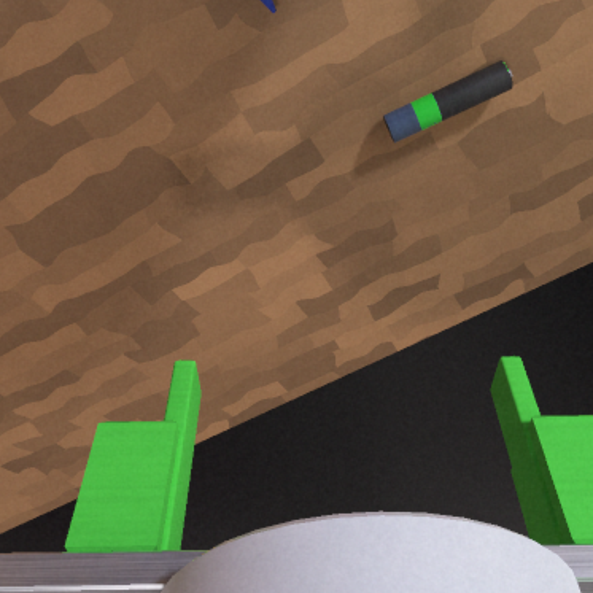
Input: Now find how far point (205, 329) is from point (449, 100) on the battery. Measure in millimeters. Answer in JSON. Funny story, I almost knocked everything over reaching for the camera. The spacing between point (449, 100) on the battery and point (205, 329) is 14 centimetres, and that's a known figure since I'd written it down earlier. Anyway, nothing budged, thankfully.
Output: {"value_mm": 140}
